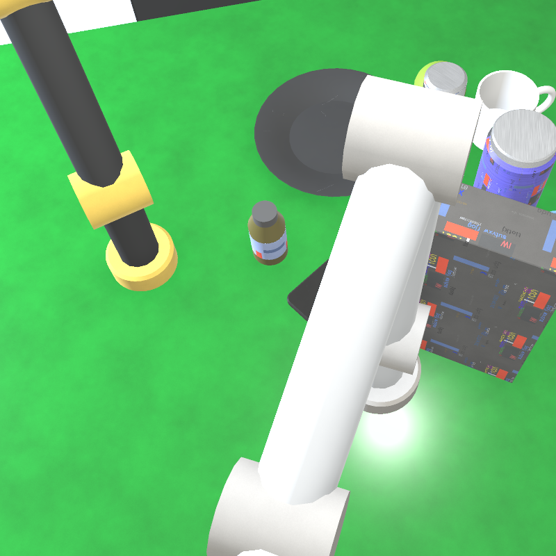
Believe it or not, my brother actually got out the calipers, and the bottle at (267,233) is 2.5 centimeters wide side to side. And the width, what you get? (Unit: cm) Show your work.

Physical size = 2.5 cm (from the question)
So the width is 2.5 cm.
